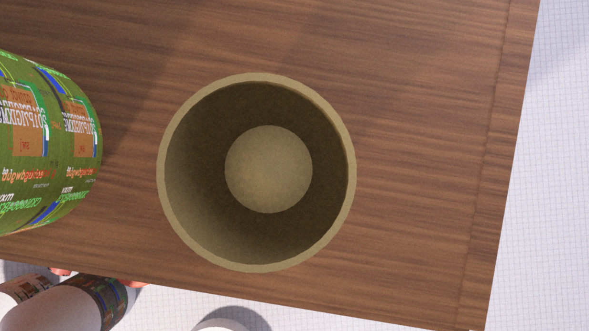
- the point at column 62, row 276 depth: 0.88 m.
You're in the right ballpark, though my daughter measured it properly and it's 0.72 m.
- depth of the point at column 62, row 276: 0.72 m.
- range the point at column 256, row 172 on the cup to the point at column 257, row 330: 0.5 m.
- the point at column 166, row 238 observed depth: 0.26 m.
